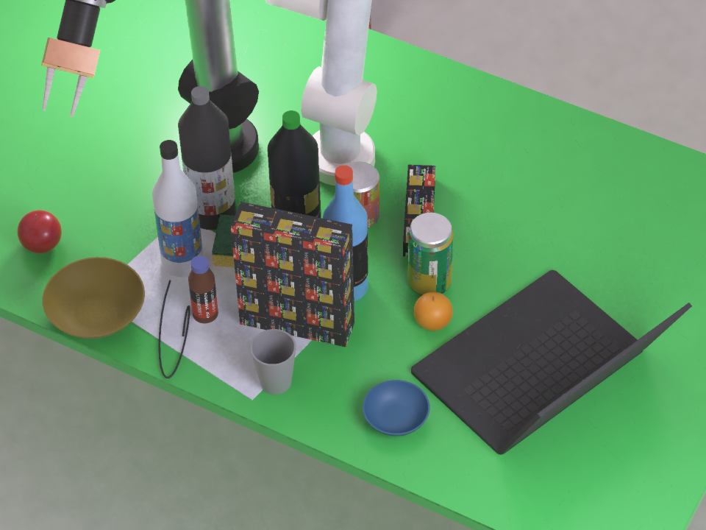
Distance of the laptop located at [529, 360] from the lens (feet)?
roughly 11.6 feet
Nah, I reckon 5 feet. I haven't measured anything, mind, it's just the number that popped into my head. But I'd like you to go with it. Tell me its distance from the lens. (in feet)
roughly 11.6 feet
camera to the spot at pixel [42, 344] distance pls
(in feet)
roughly 15 feet
